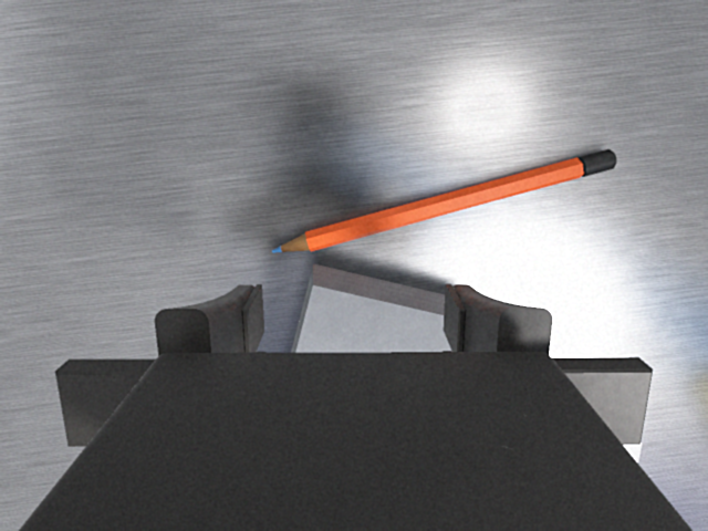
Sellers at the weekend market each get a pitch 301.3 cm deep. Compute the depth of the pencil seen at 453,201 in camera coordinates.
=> 17.9 cm
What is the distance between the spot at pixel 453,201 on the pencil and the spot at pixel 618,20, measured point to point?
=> 7.9 cm
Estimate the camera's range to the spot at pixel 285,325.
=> 19.5 cm
